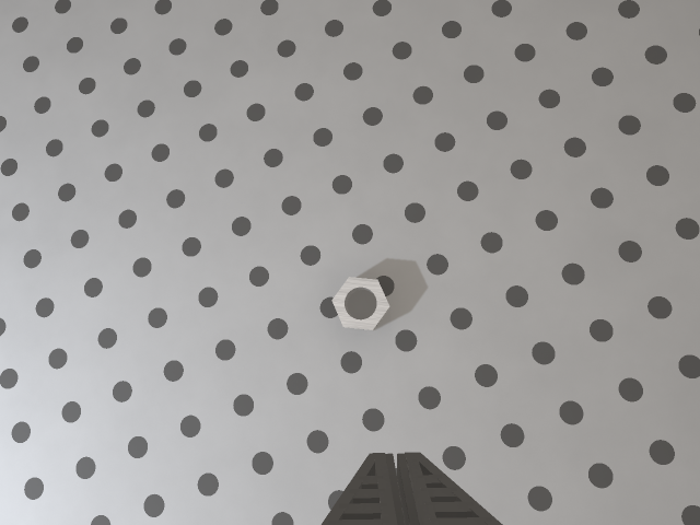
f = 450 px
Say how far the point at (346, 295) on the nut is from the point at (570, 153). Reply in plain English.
Measured in 3D, the distance from the point at (346, 295) on the nut to the point at (570, 153) is 21.4 centimeters.
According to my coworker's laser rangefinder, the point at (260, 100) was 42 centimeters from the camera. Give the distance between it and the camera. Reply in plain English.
The camera sees the point at (260, 100) at a depth of 42 centimeters.
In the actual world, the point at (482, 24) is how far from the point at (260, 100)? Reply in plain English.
Measured in 3D, the distance from the point at (482, 24) to the point at (260, 100) is 21.5 centimeters.
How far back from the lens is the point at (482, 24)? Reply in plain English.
Seen from the camera, the point at (482, 24) lies at a depth of 40.9 centimeters.
